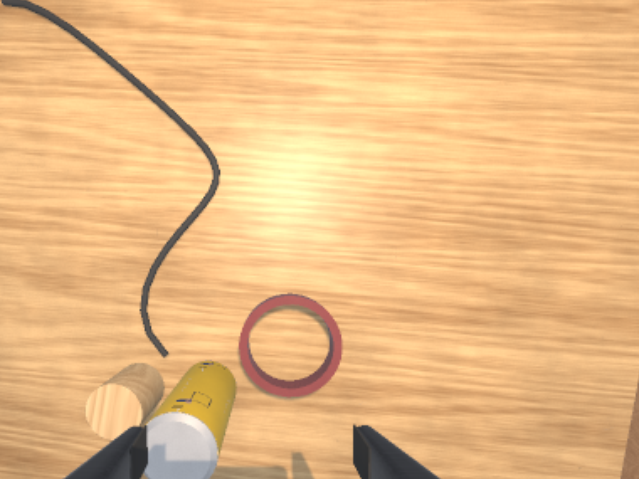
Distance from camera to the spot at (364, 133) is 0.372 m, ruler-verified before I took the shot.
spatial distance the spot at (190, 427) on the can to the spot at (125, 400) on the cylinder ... 0.097 m
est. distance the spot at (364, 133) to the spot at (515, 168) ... 0.133 m
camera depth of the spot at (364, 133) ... 0.372 m
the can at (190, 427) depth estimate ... 0.21 m
